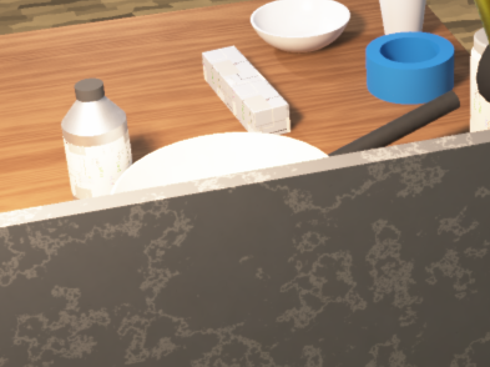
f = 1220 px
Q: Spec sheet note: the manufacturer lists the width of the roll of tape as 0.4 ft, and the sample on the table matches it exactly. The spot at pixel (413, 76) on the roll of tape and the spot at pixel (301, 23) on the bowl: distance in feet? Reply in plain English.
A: Straight line: 1 ft.
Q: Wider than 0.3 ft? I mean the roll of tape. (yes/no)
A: yes
